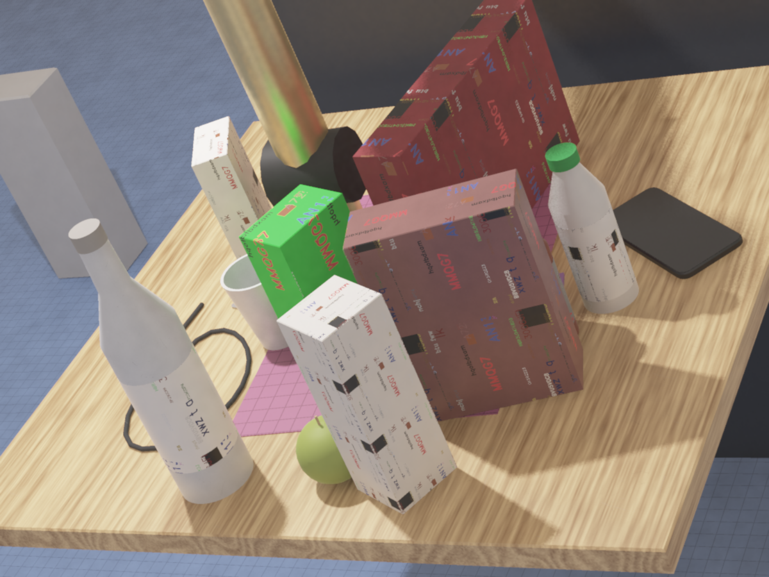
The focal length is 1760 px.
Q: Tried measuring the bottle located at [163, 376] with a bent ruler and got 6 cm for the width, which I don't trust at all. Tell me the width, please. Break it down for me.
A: Depth ~ 161.0 cm
Edge pixels: (117, 378), (190, 339)
Size in pixels = sqrt((190 - 117)**2 + (378 - 339)**2) = 83 px
Real size = depth * size in pixels / focal length = 161.0 * 83 / 1760 = 7.6 cm
